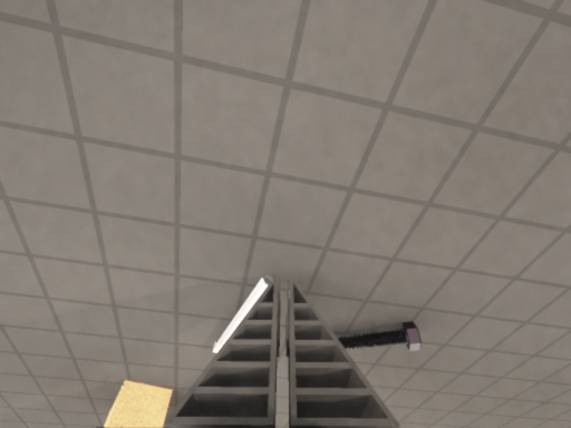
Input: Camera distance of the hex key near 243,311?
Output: around 150 millimetres
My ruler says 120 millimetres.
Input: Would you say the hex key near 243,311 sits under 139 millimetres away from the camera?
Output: yes
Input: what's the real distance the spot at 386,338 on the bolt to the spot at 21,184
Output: around 140 millimetres
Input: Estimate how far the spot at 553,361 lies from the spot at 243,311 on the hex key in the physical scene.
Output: around 163 millimetres
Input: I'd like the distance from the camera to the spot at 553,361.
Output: around 156 millimetres
